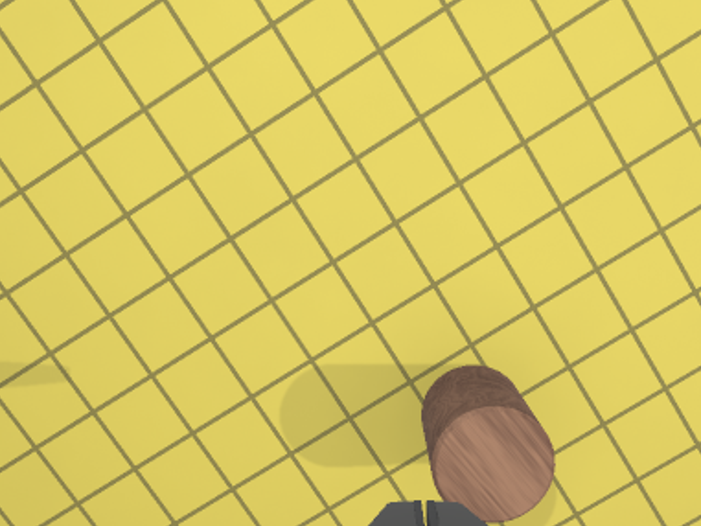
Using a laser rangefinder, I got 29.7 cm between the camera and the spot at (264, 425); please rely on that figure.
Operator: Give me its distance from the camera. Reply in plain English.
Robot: The camera is separated from the spot at (264, 425) by 29.7 cm.
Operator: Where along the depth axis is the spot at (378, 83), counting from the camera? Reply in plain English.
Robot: The depth at the spot at (378, 83) is 27.7 cm.
